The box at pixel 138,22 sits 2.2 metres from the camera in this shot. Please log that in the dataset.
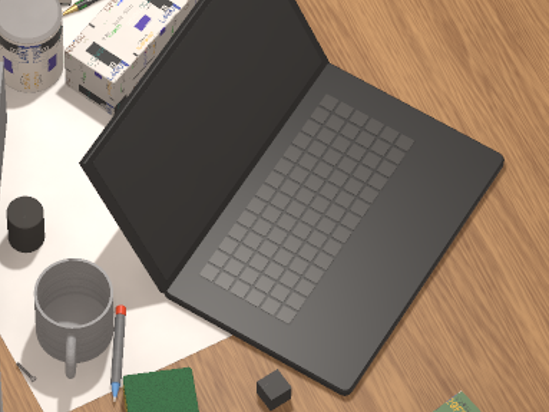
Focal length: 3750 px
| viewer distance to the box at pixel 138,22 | 2.2 metres |
